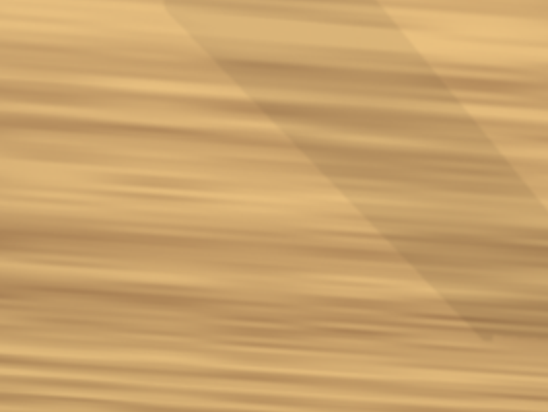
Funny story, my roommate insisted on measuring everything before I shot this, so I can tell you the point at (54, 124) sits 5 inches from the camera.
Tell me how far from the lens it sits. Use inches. 5
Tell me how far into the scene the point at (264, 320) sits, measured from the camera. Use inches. 5.2
